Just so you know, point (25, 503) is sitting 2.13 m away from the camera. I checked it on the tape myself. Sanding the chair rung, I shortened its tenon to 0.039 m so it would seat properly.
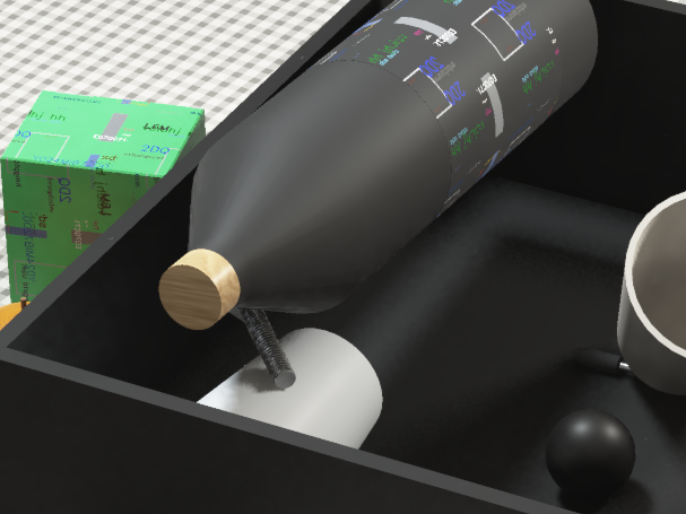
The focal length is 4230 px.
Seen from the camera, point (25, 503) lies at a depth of 2.13 m.
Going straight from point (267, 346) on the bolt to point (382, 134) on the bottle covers 0.12 m.
